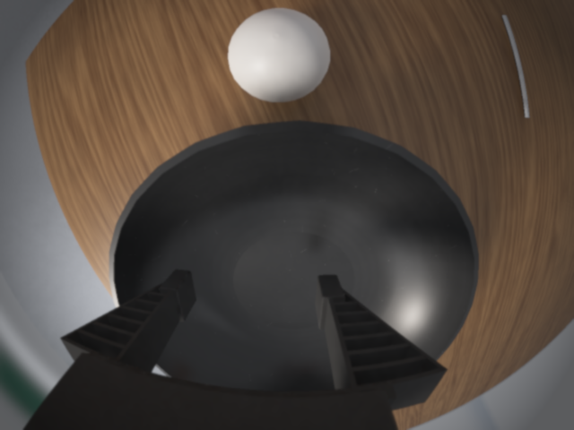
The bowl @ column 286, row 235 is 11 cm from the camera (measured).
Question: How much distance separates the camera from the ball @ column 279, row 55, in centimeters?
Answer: 5.6 centimetres.

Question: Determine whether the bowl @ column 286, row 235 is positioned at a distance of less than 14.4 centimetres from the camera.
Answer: Yes

